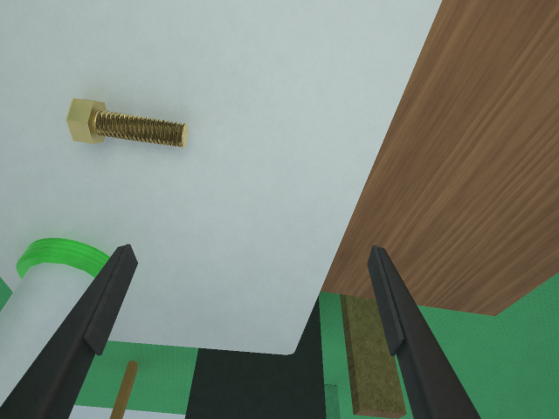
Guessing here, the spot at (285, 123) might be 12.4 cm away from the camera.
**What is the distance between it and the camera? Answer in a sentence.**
It's 21.8 cm away.

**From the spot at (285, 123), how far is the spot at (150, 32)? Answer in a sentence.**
It's about 9.1 cm.

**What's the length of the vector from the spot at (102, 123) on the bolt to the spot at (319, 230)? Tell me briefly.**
18.2 cm or so.

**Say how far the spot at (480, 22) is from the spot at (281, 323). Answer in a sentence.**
They're about 35.6 cm apart.

